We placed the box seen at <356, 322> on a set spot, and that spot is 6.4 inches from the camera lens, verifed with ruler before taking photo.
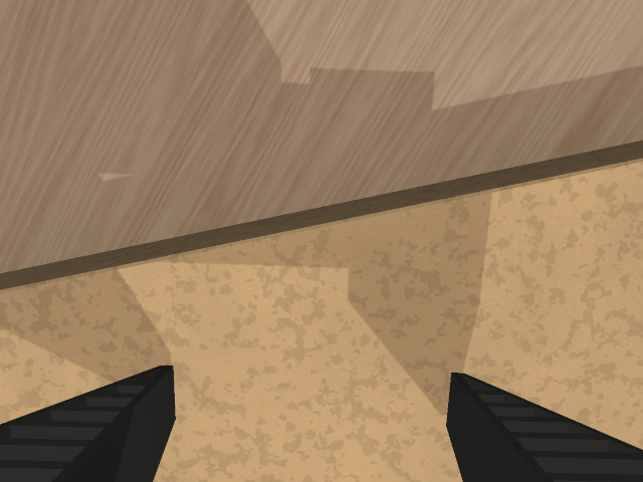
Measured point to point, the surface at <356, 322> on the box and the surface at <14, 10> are 6.1 inches apart.
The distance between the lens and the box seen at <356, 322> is 6.4 inches.
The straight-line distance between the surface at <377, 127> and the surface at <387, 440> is 4.3 inches.
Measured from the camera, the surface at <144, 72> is 6.9 inches away.
